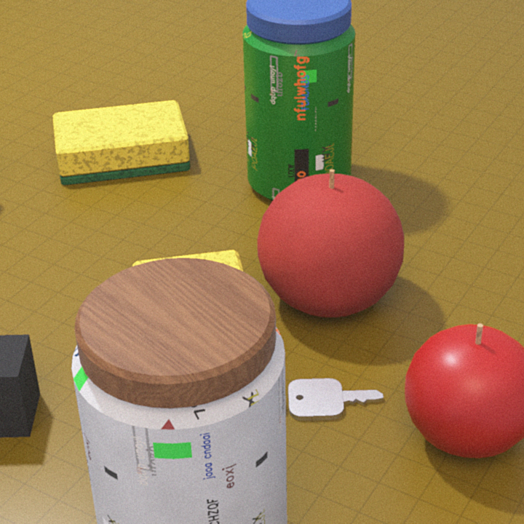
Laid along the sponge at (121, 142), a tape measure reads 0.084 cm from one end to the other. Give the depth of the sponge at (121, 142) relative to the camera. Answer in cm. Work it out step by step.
0.084 cm can't be right, so I'll go by the picture.
Actual size ≈ 8.4 cm
Endpoints: (56, 149), (186, 134)
Apparent size = √((186 − 56)² + (149 − 134)²) = 131 px
Focal length ≈ 1080 px
Distance from the camera = focal length × actual size ÷ apparent size = 1080 × 8.4 ÷ 131 = 69.3 cm
